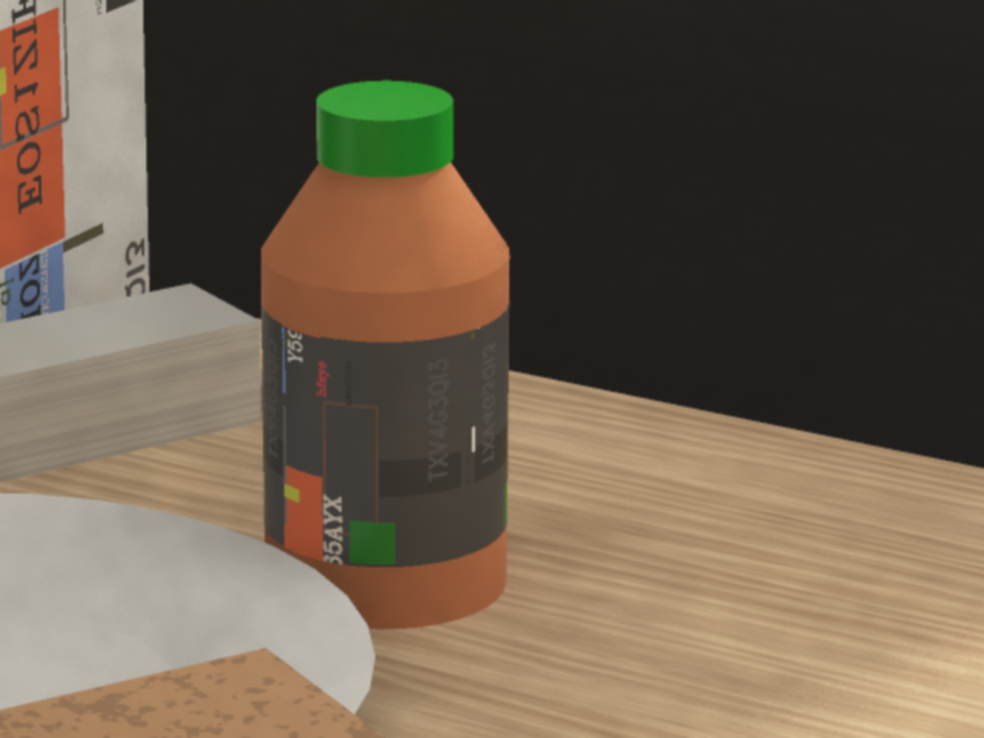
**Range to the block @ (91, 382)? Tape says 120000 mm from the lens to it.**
I think there's been a mix-up: it looks like 1041 mm, not 120000 mm.

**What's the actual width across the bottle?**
~55 mm

